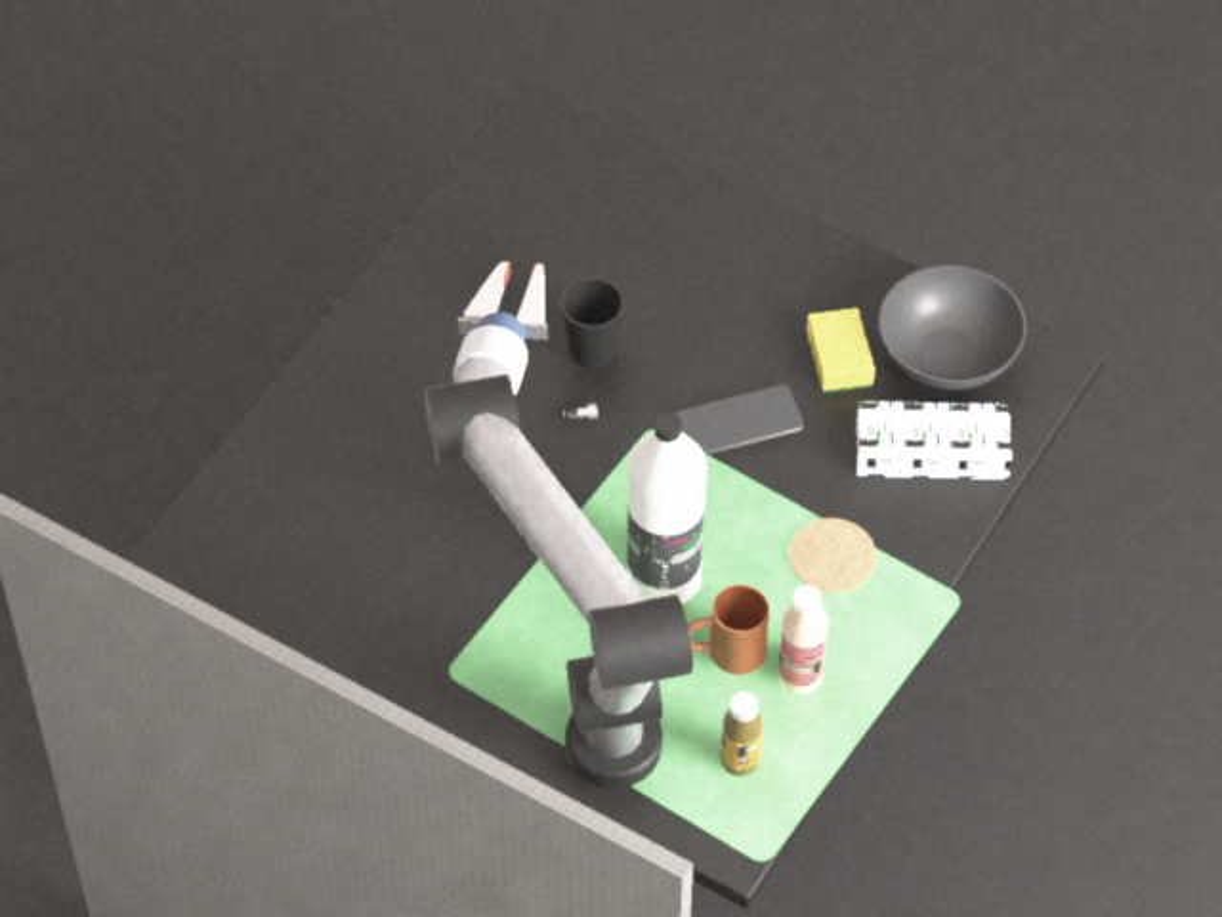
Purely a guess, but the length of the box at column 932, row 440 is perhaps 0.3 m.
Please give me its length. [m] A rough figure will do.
Approx. 0.2 m.
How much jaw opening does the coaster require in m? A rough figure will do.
Approx. 0.1 m.
